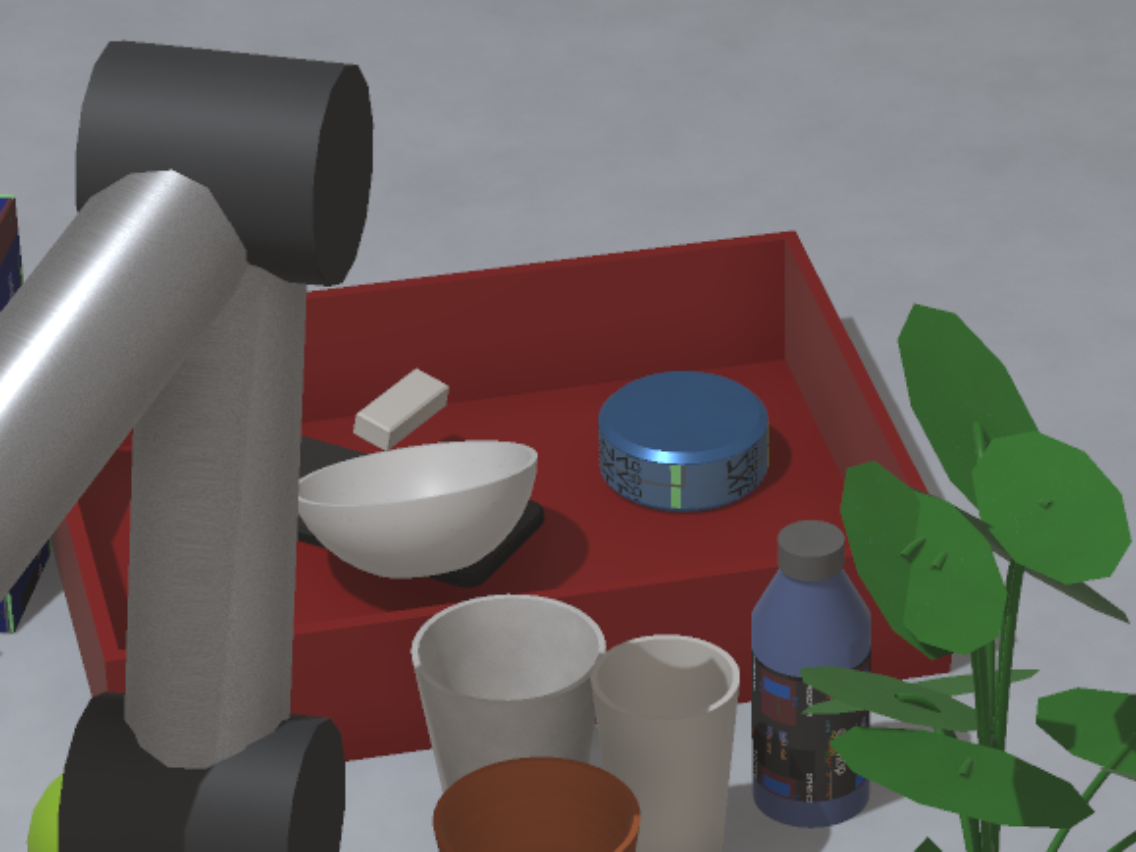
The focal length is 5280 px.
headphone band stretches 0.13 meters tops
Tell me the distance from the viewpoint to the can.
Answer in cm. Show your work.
Physical span: about 8.4 cm
Endpoints: (599, 441), (768, 441)
Apparent span = 768 - 599 = 169 px
Depth = focal length * physical span / apparent span = 5280 * 8.4 / 169 = 262.4 cm
